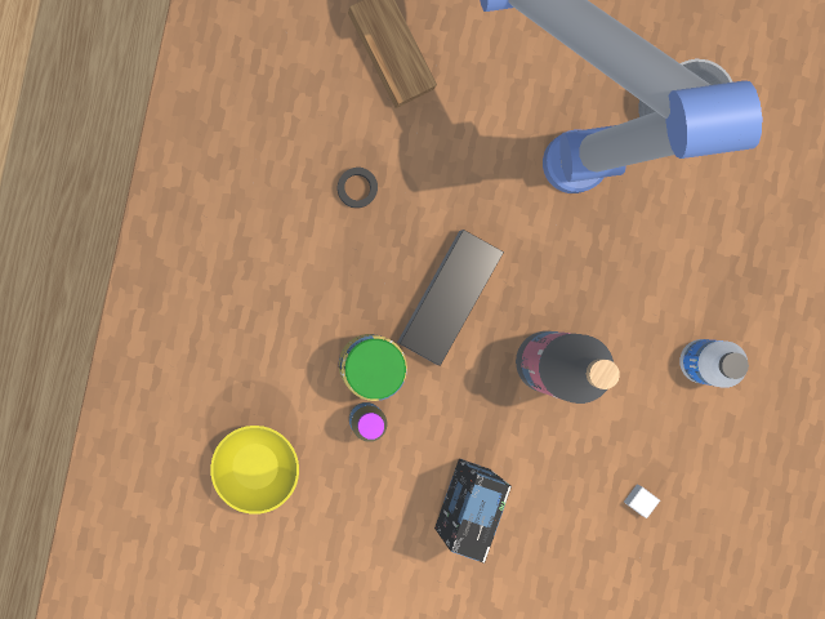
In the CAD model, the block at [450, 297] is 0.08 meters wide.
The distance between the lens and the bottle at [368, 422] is 2.23 meters.
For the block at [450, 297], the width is 0.08 meters.
